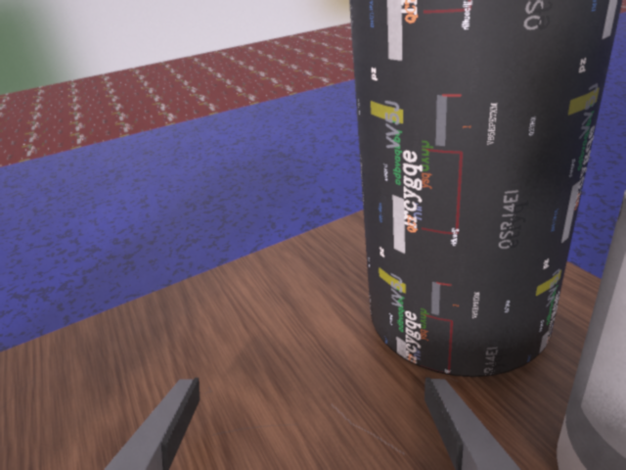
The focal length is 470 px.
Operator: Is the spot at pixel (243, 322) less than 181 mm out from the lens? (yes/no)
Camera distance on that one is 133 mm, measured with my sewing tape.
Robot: yes
